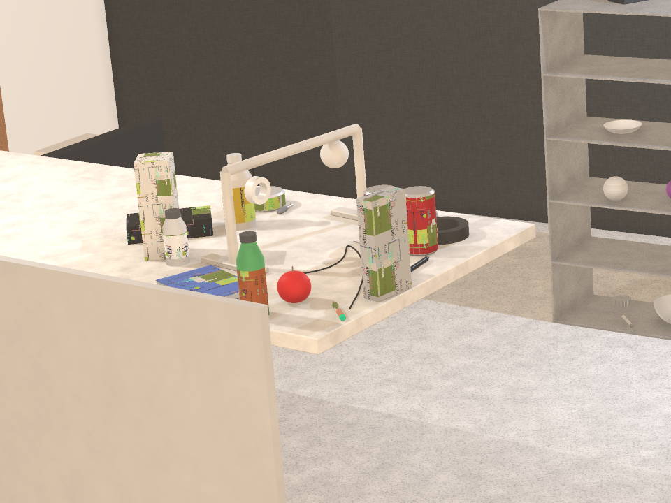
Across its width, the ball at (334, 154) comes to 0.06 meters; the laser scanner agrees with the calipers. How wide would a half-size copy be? It works out to 0.03 meters.
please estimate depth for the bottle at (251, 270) 3.71 meters from the camera.
